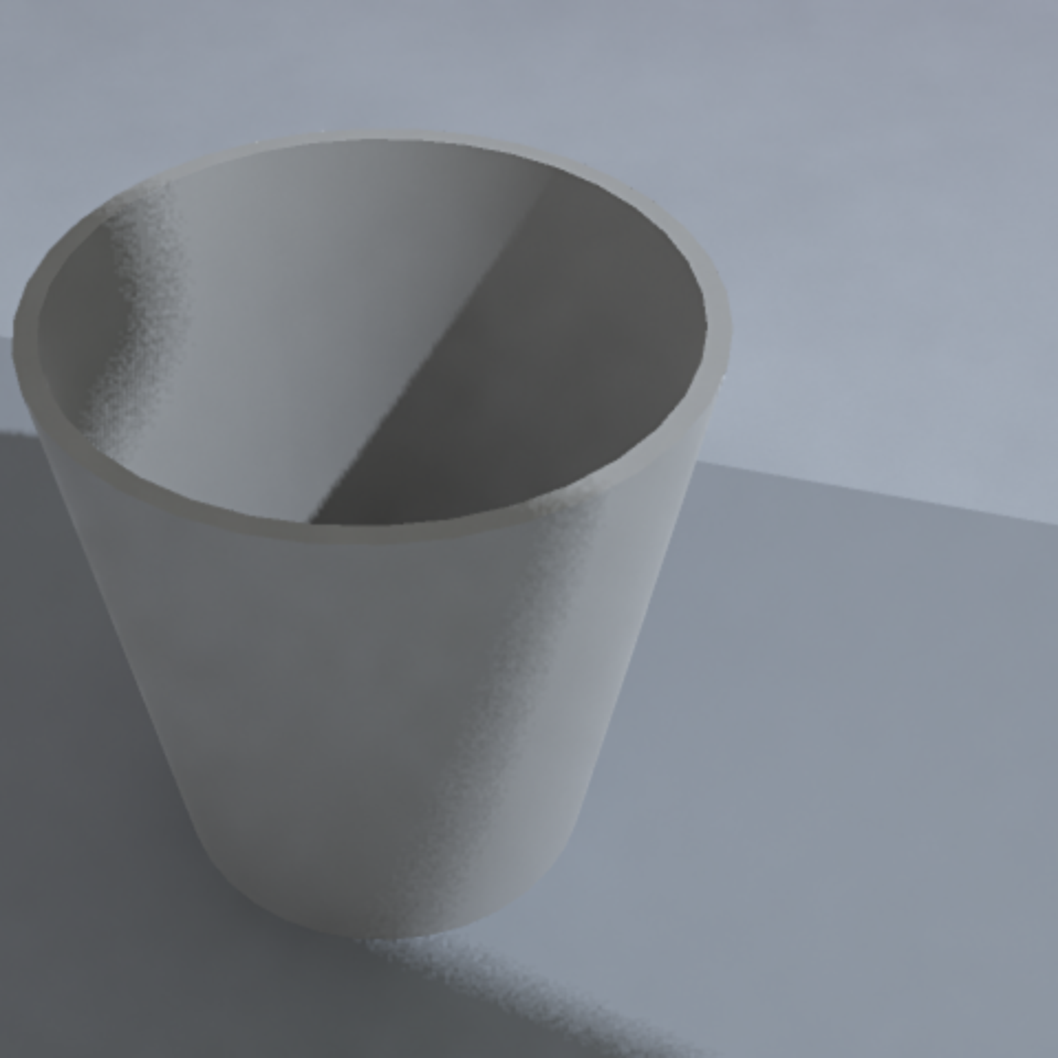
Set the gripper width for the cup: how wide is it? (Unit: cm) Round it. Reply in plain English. 8 cm
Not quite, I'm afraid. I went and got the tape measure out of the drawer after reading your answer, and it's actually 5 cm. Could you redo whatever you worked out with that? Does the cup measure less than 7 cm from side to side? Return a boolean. True
